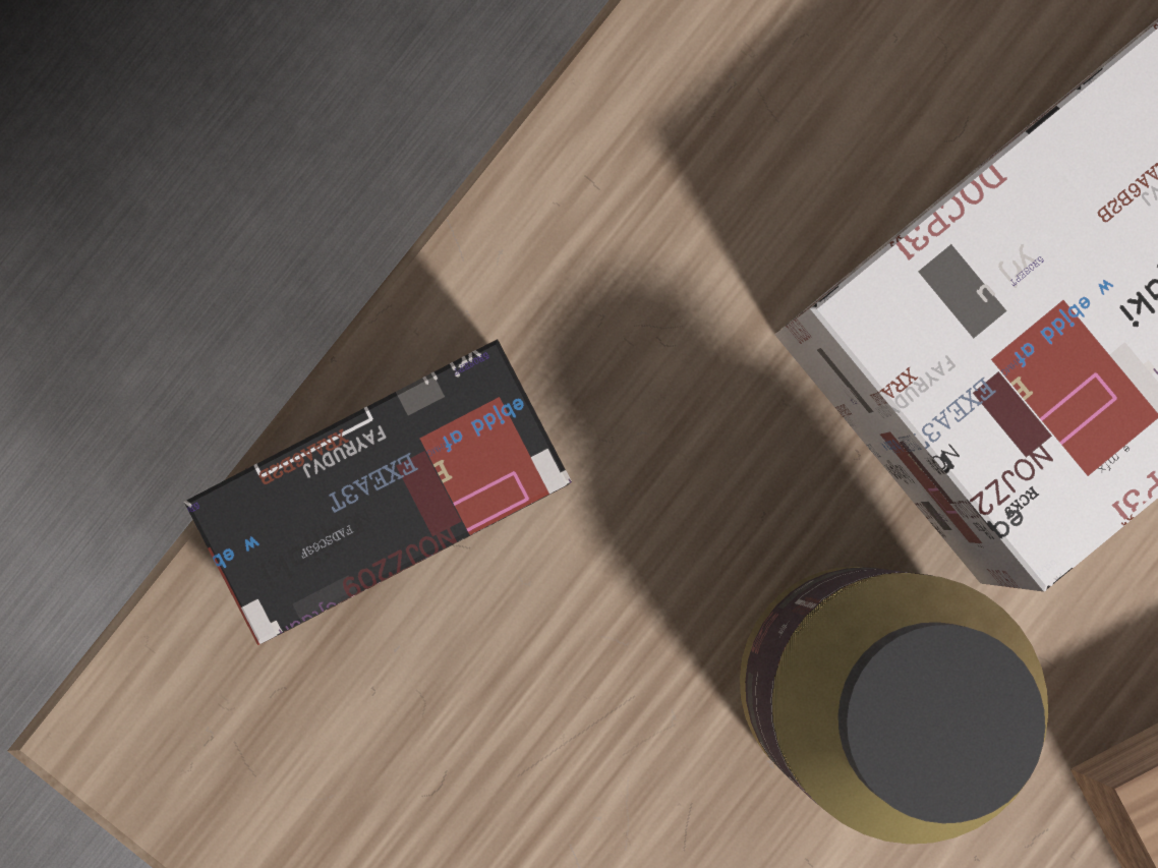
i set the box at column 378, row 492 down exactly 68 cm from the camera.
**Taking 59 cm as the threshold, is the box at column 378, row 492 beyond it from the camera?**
Yes.

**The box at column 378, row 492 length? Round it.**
8 cm end to end.

